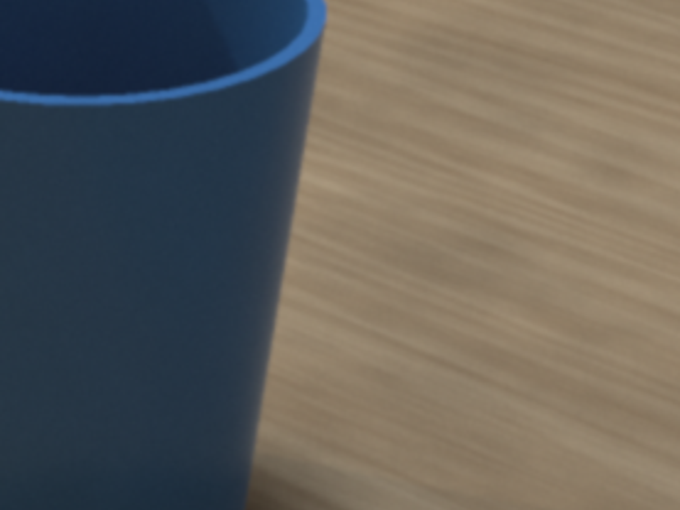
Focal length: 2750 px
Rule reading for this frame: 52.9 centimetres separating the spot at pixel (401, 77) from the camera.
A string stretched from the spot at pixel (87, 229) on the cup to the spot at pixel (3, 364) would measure 2.5 centimetres.
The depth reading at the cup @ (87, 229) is 33.8 centimetres.
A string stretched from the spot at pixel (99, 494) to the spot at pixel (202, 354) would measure 2.4 centimetres.
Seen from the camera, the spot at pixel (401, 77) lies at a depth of 52.9 centimetres.
